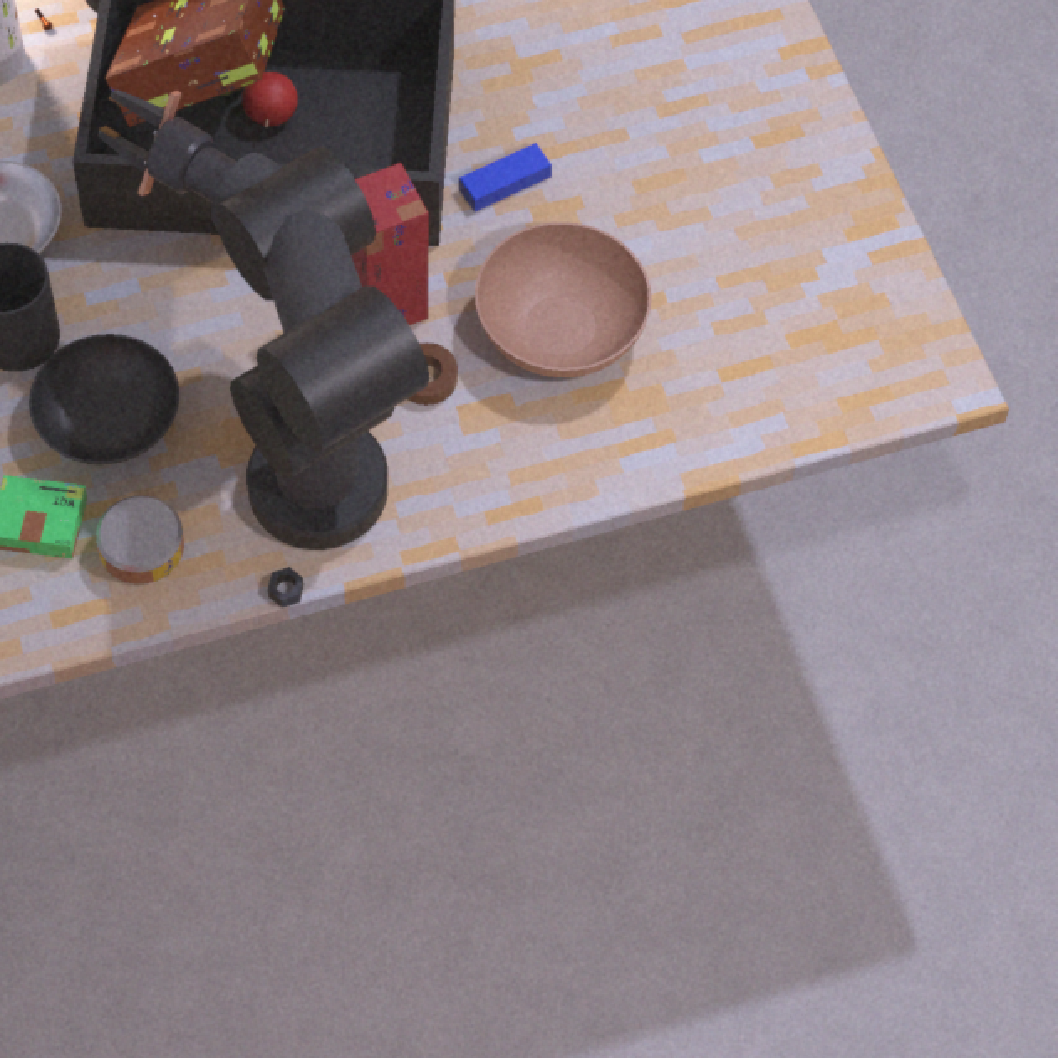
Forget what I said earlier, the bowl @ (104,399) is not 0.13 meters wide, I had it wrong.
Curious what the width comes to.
0.15 meters
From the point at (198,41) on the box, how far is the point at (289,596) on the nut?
0.58 meters
